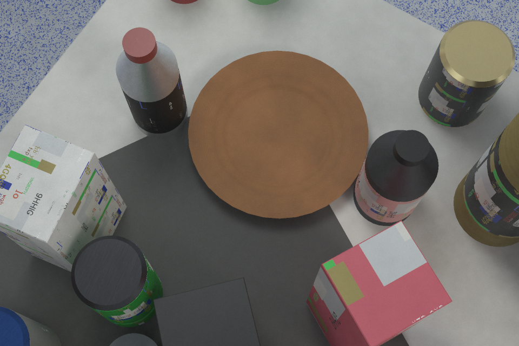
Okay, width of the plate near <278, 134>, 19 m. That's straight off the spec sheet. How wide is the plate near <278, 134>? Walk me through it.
19 m can't be right, so I'll go by the picture.
Depth ≈ 79.3 cm
Edge pixels: (188, 134), (368, 134)
Span in pixels = 368 - 188 = 180 px
Focal length ≈ 740 px
Real span = depth * span in pixels / focal length = 79.3 * 180 / 740 = 19.3 cm
